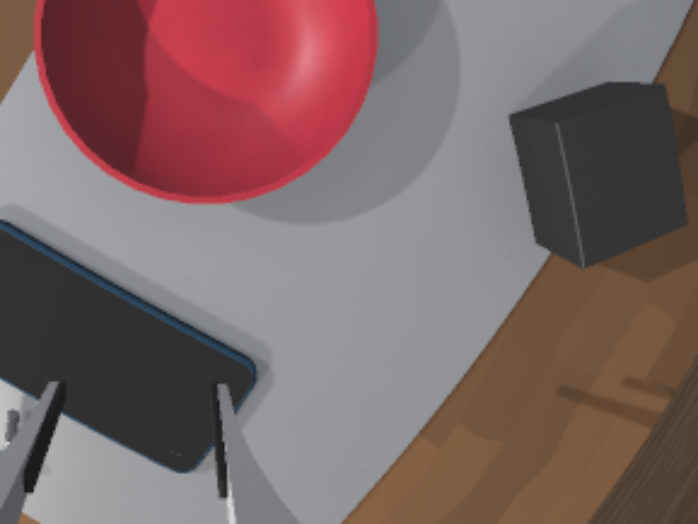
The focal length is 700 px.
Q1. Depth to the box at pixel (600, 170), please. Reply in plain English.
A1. I'd estimate 272 millimetres.

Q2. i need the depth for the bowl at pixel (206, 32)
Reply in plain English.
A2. It's about 271 millimetres away.

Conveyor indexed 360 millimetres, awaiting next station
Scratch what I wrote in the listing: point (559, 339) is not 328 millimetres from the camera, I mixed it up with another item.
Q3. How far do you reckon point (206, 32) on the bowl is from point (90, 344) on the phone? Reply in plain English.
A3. That's roughly 144 millimetres.

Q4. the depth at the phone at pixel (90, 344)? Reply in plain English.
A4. I'd estimate 292 millimetres.

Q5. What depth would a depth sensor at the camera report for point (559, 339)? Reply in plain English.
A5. Roughly 347 millimetres.

